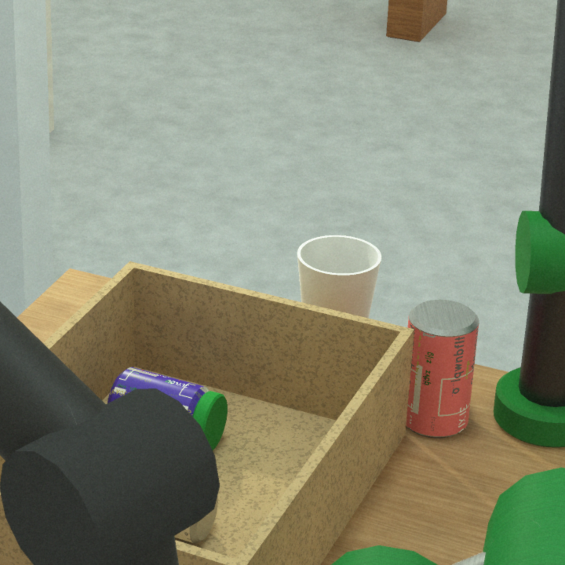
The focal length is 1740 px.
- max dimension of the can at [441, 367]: 13 centimeters.
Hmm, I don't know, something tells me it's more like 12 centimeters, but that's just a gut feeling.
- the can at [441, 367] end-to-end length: 13 centimeters.
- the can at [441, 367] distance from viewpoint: 165 centimeters.
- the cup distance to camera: 184 centimeters.
